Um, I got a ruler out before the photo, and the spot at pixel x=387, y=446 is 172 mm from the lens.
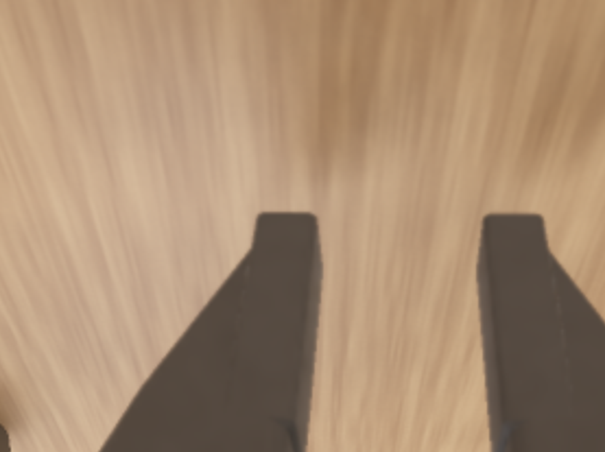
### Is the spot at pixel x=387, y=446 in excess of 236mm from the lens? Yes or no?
No

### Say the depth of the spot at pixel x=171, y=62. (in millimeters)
94mm.

